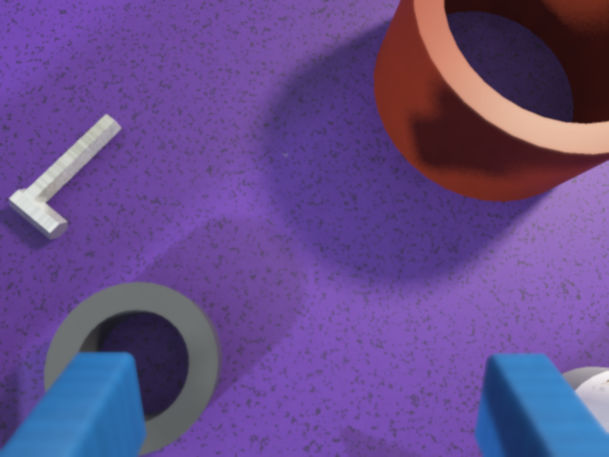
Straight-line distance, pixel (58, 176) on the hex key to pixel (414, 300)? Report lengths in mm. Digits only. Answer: 131
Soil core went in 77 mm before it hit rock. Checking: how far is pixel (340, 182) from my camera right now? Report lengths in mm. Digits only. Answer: 172
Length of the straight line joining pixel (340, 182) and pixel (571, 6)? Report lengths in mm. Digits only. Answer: 114
